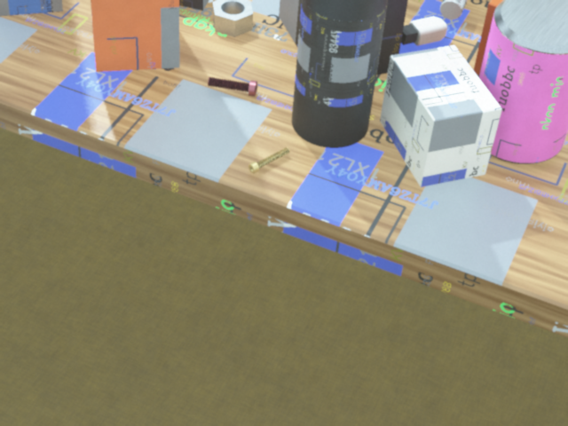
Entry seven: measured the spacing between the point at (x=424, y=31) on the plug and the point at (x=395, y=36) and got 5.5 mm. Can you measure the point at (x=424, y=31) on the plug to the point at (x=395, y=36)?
5.5 mm can't be right. It looks like about 5.5 cm.
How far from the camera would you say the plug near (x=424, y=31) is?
93.2 cm
